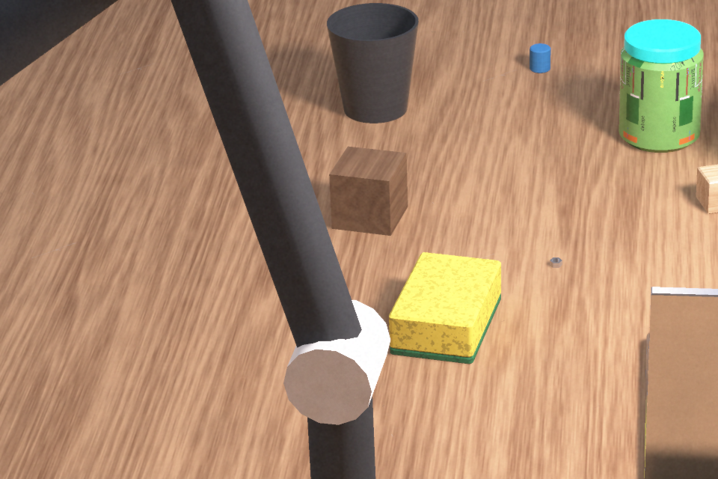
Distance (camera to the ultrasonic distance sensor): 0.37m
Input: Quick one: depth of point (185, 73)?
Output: about 2.41m
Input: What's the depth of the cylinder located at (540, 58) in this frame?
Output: about 2.38m
